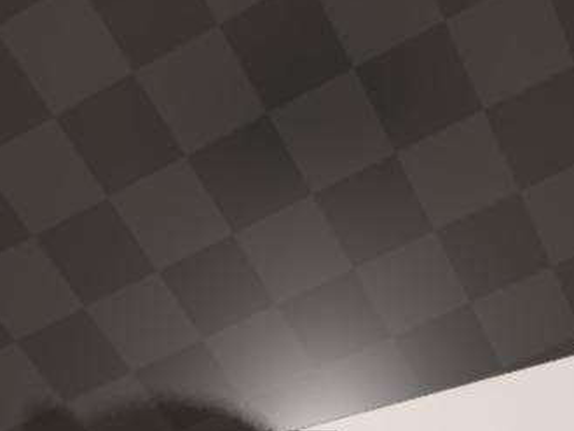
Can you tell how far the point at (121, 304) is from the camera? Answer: 21.1 cm
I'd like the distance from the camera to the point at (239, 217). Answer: 20 cm
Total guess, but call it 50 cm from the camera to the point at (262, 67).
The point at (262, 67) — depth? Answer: 18.5 cm
